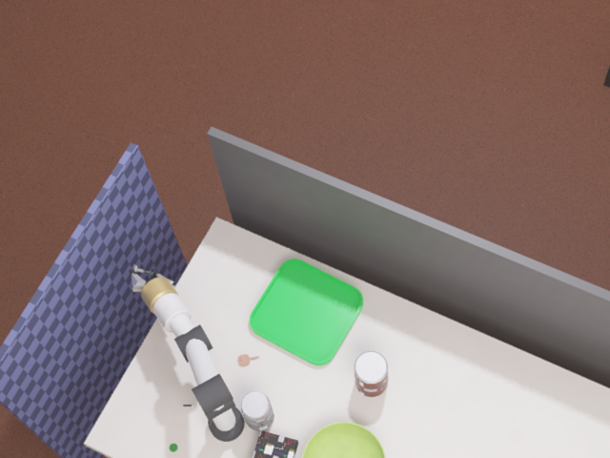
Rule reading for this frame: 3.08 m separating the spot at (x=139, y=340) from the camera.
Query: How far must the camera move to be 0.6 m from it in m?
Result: 2.48 m
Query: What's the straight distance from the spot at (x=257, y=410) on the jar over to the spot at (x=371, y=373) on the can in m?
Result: 0.26 m
